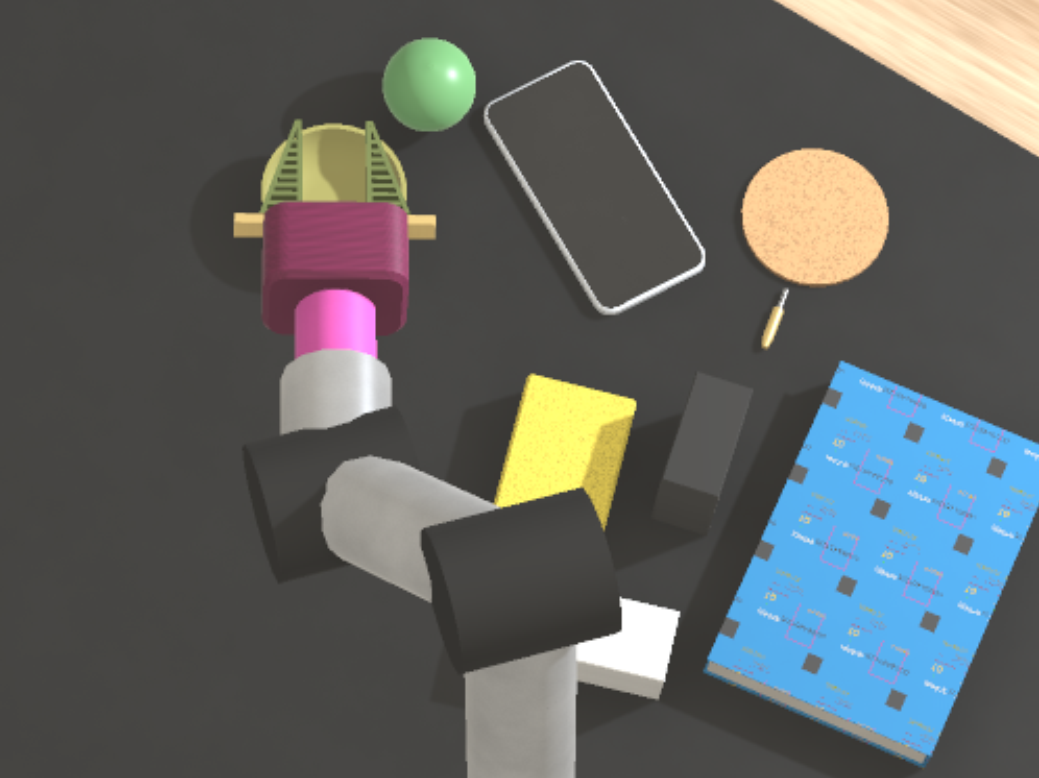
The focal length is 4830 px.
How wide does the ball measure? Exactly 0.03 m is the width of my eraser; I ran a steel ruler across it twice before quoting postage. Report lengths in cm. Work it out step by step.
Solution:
Distance from the camera ≈ 291.4 cm
Edge pixels: (384, 84), (474, 84)
Size in pixels = 474 - 384 = 90 px
Actual size = distance from the camera · size in pixels / focal length = 291.4 · 90 / 4830 = 5.4 cm
